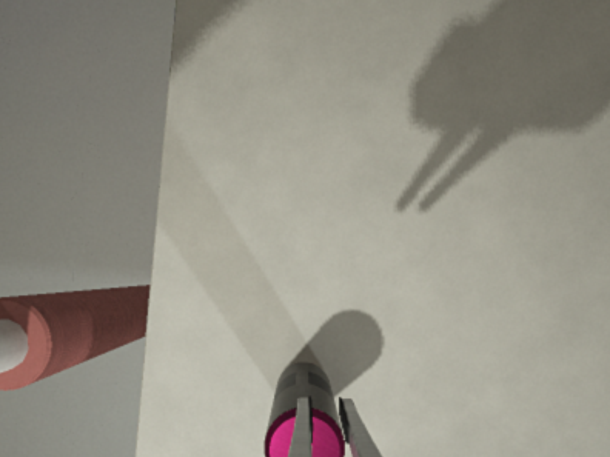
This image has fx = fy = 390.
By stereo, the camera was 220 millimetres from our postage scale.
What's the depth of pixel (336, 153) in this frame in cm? approx. 39.1 centimeters
